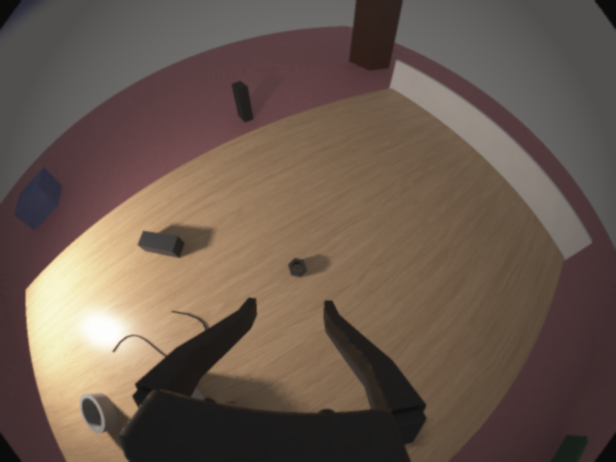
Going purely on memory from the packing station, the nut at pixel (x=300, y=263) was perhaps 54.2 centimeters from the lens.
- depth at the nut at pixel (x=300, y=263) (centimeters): 44
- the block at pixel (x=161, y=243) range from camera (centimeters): 42.8
